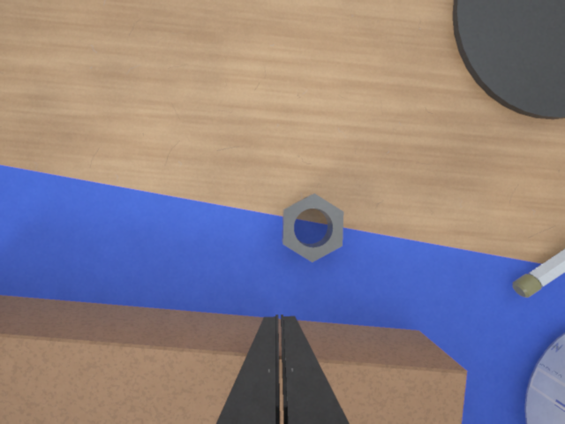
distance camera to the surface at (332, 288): 15.5cm.
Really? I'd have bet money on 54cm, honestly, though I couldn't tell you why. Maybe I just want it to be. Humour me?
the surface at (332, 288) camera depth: 15.5cm.
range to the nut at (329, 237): 14.2cm.
